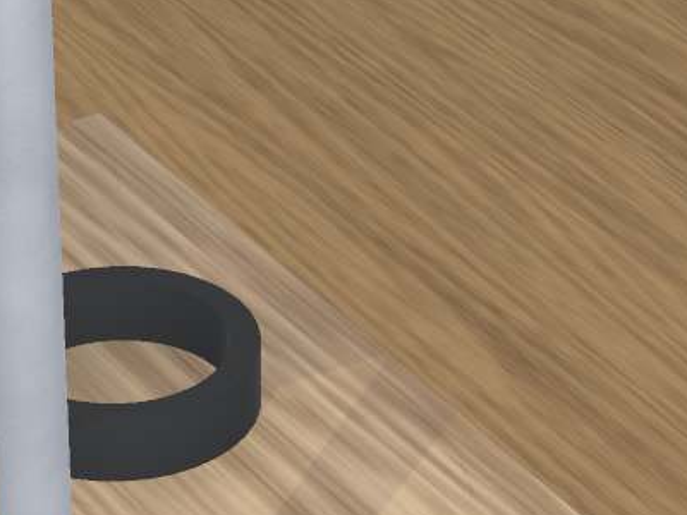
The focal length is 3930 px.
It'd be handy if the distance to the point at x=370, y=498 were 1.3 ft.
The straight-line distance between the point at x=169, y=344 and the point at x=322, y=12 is 5.4 ft.
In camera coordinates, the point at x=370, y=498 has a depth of 4.2 ft.
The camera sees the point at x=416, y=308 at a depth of 8.6 ft.
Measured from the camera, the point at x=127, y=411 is 4.2 ft away.
